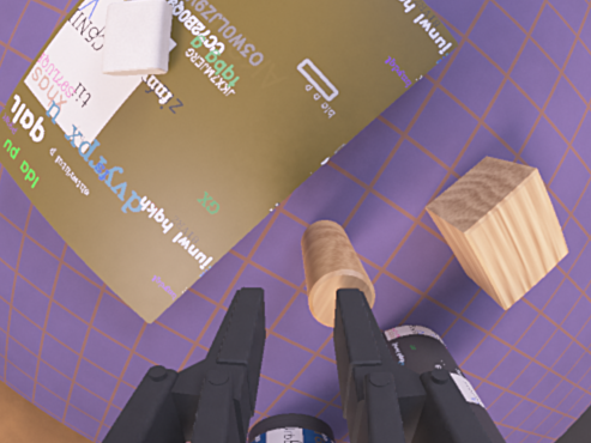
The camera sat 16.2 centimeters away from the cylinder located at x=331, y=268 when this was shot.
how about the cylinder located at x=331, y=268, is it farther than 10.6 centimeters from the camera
Yes.

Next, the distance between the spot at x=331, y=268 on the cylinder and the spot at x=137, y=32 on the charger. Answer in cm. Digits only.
15.4

